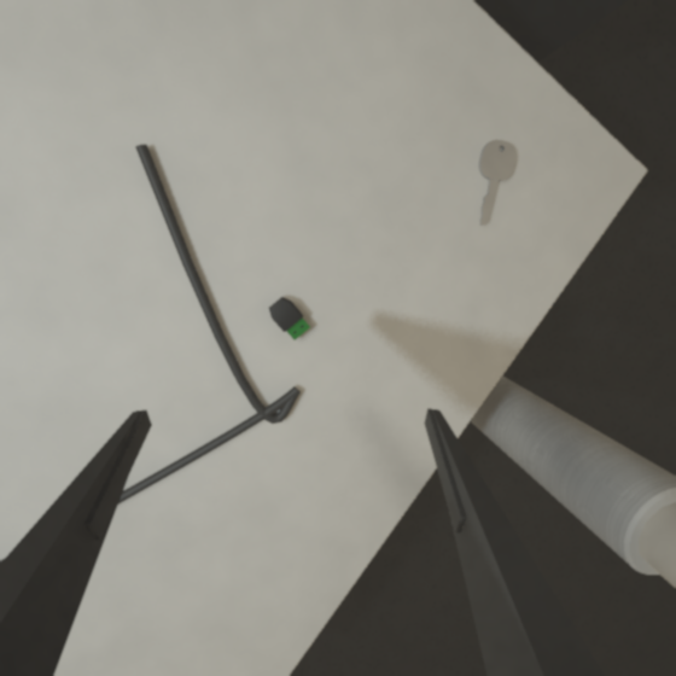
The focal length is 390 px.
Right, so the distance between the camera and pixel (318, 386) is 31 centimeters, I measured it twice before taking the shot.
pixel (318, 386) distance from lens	31 centimeters
